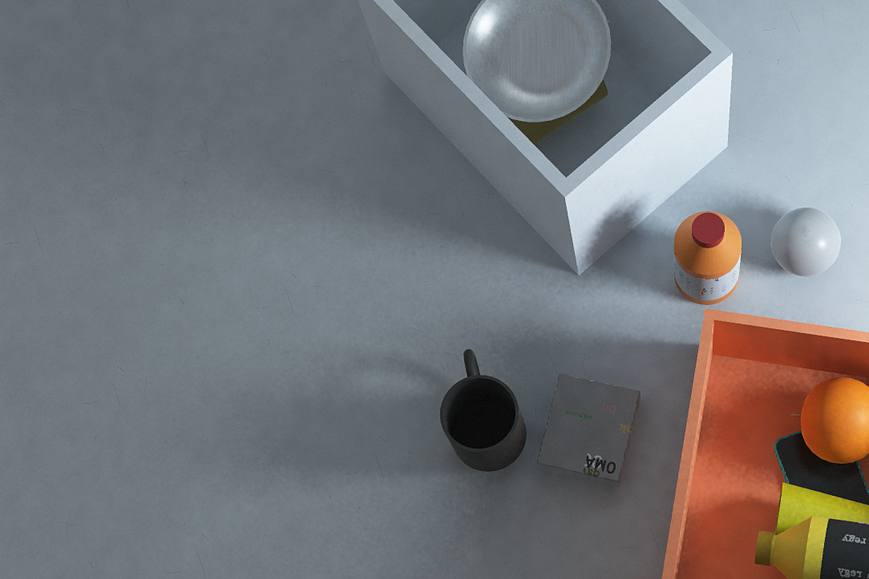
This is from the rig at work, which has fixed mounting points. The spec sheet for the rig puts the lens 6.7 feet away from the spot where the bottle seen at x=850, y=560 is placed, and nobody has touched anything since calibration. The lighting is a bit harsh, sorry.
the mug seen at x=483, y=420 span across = 0.4 feet
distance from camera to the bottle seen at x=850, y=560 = 6.7 feet
